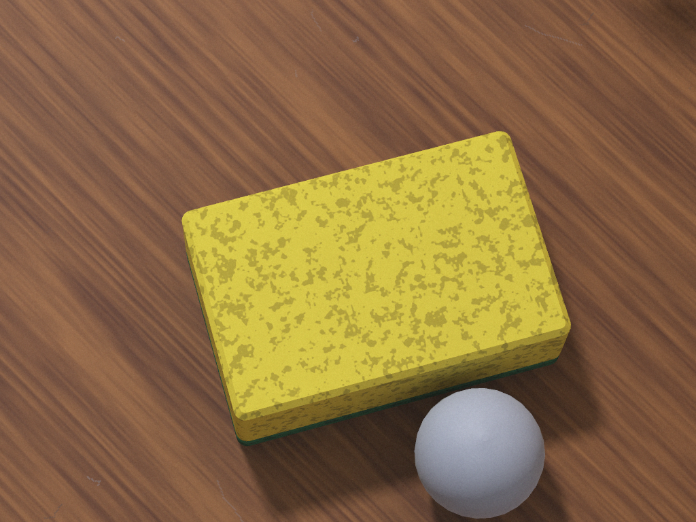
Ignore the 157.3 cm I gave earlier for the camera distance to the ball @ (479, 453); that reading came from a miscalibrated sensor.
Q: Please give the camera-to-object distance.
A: Seen from the camera, the ball @ (479, 453) lies at a depth of 72.4 cm.
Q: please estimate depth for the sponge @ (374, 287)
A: The sponge @ (374, 287) sits 74.4 cm from the camera.
